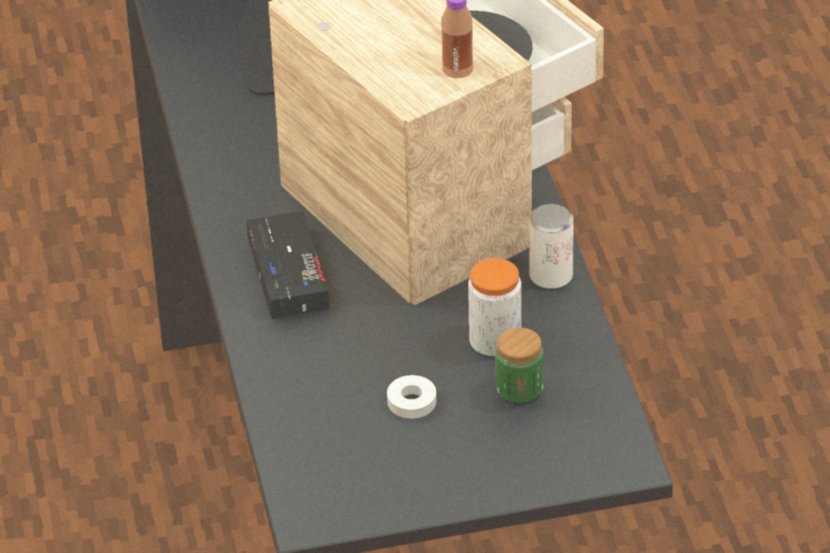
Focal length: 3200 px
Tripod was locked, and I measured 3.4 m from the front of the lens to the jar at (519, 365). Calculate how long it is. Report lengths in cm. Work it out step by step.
Depth = 340.0 cm (from the question)
Opposite edges: (519, 327), (519, 402)
Apparent size = 402 - 327 = 75 px
Actual size = depth * apparent size / focal length = 340.0 * 75 / 3200 = 8.0 cm
